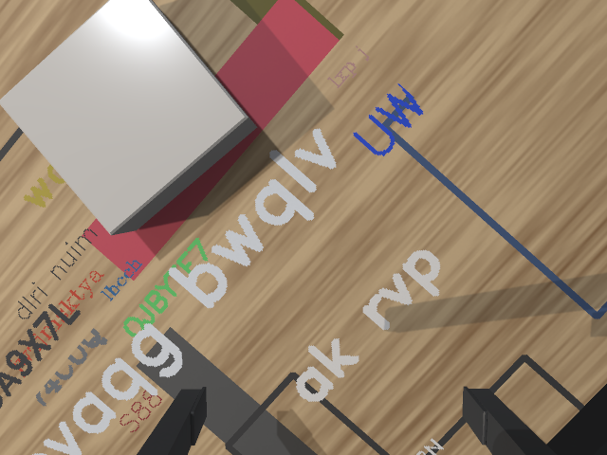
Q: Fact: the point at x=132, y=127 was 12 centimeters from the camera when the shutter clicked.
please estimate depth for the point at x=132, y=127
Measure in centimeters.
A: I'll go with the given 12 centimeters.
